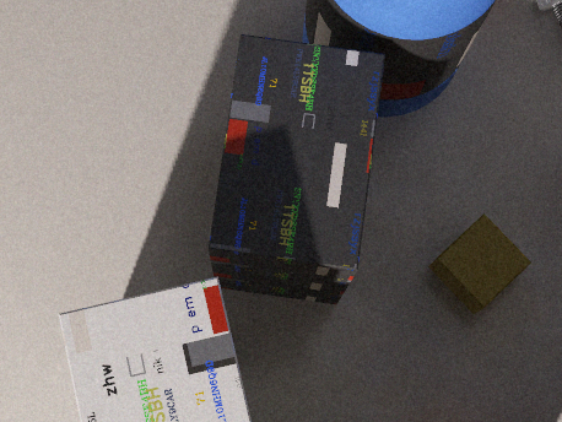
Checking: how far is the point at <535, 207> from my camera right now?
31.2 inches
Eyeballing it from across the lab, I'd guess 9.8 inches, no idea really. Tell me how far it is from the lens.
31.2 inches
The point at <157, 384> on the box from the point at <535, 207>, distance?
11.4 inches
